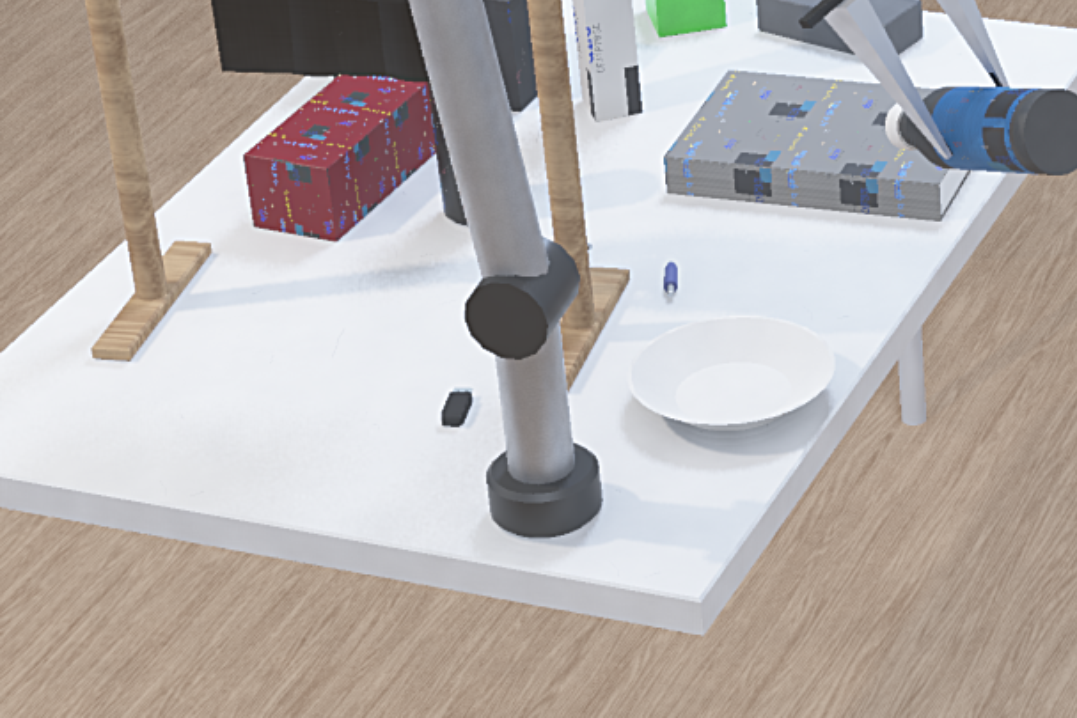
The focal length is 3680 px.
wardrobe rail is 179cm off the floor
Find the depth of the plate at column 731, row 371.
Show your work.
True span ≈ 14.4 cm
Edges: (628, 373), (833, 373)
Apparent span = 833 - 628 = 205 px
Depth = focal length * true span / apparent span = 3680 * 14.4 / 205 = 258.5 cm
